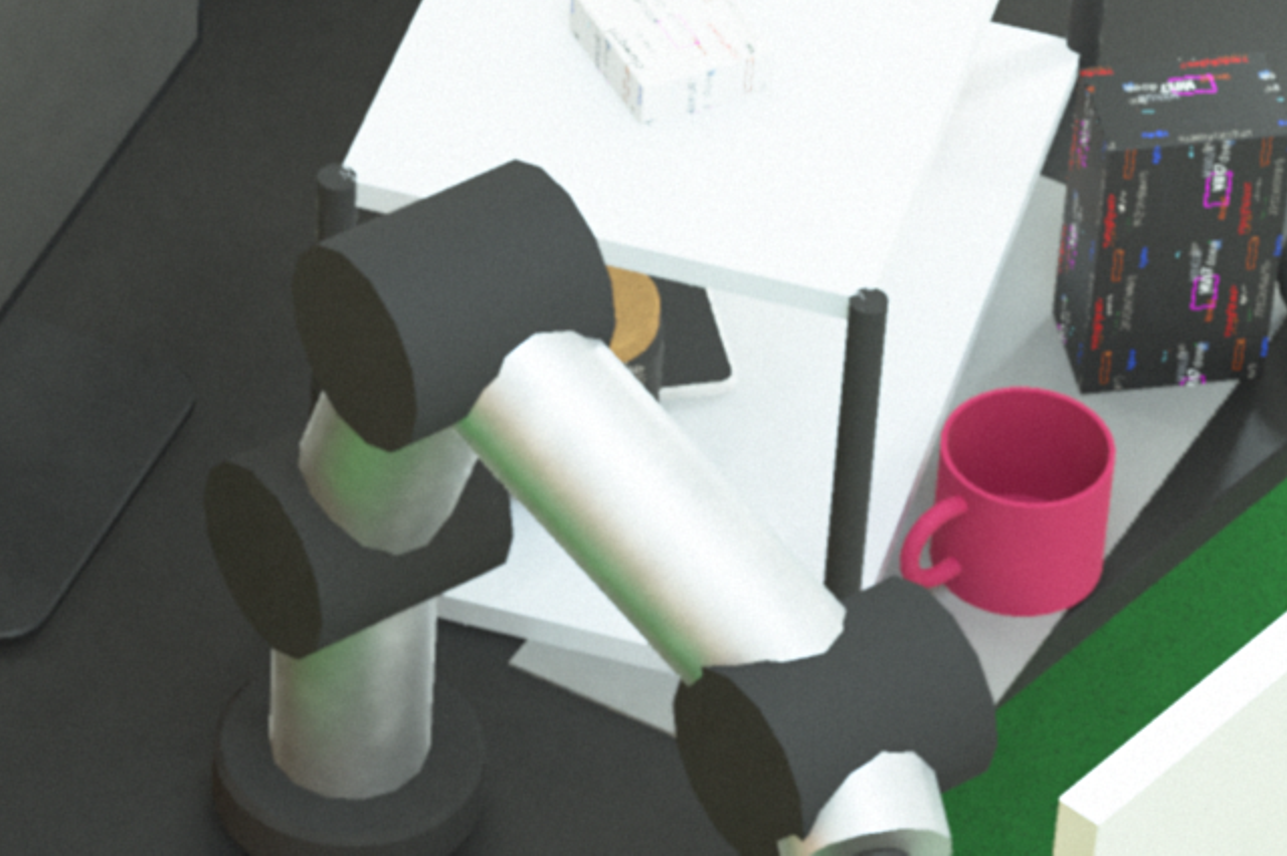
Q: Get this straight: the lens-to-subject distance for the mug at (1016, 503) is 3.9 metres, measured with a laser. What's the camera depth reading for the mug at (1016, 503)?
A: 3.9 metres
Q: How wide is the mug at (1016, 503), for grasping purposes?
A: 0.08 metres
